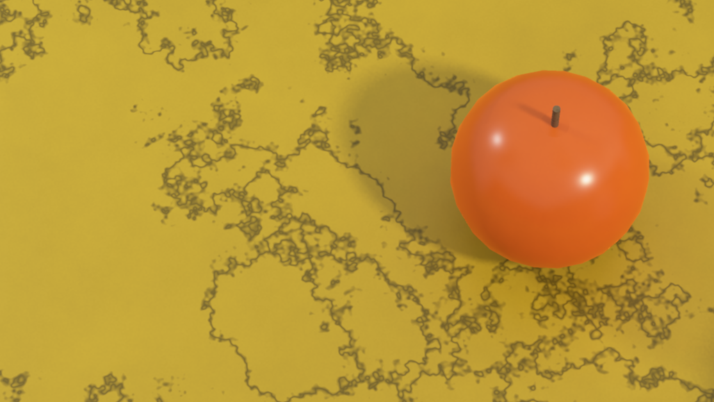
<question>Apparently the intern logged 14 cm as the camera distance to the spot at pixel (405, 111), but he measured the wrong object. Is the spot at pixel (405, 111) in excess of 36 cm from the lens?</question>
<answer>yes</answer>
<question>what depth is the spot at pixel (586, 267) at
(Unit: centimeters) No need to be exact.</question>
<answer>91 cm</answer>
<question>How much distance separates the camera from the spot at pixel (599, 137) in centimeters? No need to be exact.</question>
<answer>86 cm</answer>
